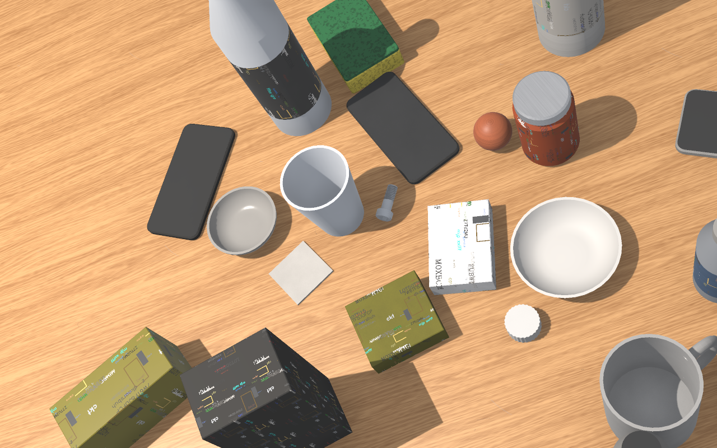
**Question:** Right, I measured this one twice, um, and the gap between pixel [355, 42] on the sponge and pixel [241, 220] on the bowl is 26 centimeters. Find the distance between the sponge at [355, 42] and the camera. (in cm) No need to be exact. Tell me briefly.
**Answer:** That's 111 centimeters.

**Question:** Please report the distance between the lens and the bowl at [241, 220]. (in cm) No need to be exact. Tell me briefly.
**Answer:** It's 109 centimeters away.

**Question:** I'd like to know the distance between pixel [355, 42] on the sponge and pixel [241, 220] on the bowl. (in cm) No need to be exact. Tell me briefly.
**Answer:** Straight line: 26 centimeters.

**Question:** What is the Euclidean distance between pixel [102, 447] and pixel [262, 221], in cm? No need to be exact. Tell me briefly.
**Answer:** I get 31 centimeters.

